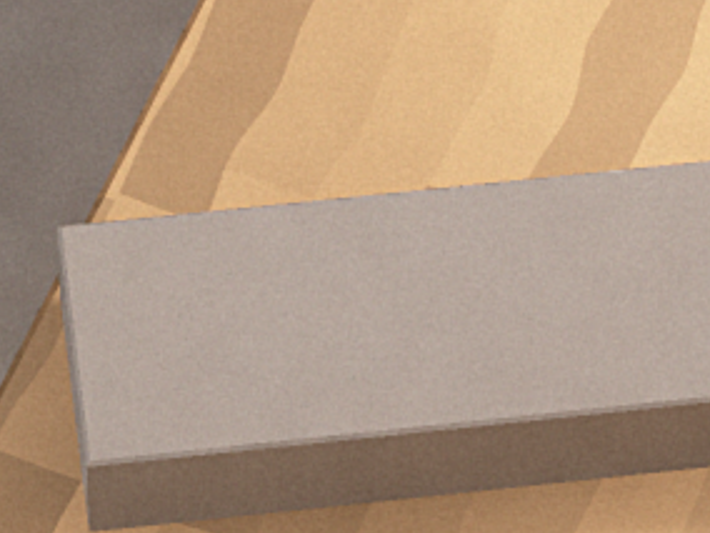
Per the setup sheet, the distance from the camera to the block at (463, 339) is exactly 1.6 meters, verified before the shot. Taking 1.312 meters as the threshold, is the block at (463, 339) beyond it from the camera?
yes
